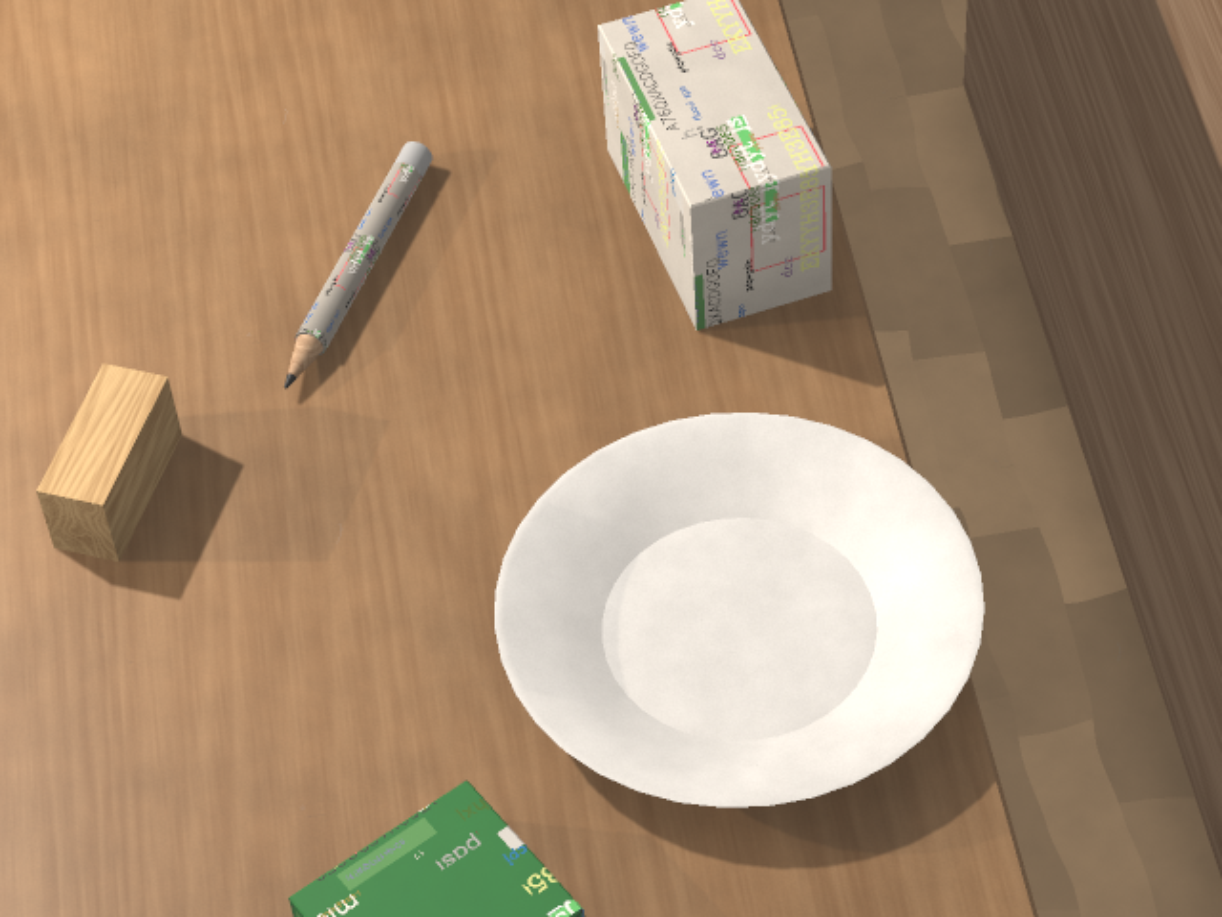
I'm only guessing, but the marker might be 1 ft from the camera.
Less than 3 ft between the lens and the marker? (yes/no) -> No.
